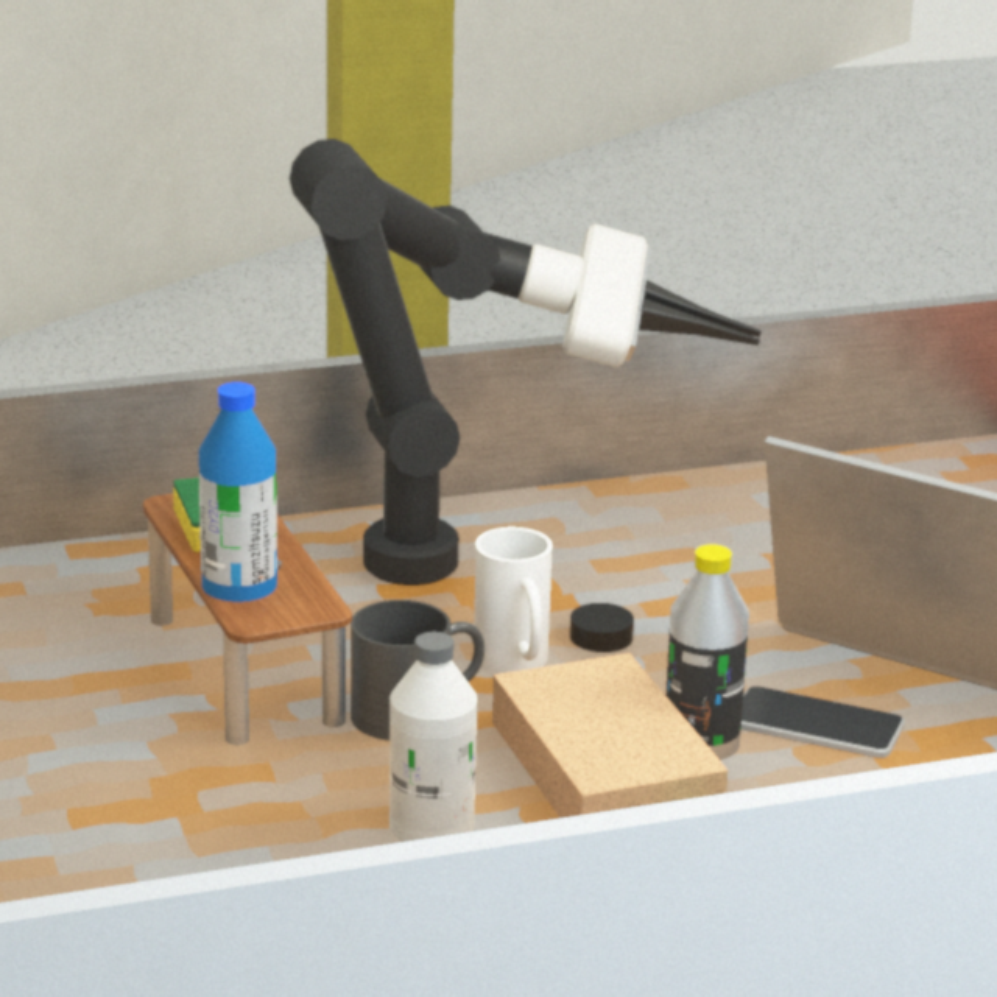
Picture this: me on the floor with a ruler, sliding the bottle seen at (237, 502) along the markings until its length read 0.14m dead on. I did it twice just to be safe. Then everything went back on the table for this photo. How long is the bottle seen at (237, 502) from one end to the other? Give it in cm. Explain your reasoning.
Actual span ≈ 14.0 cm, as given
There's nothing to calculate: the length is 14.0 cm.
